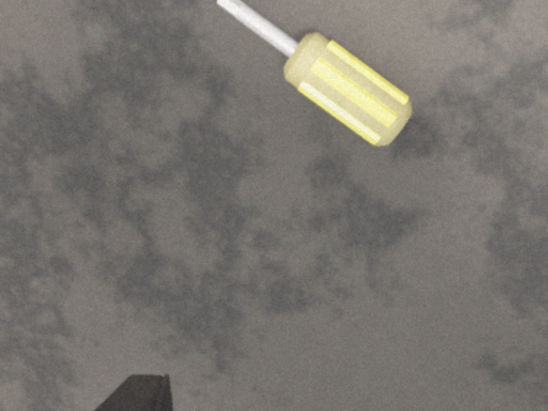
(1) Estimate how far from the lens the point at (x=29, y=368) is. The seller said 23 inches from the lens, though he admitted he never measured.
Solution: Depth: 18 inches.
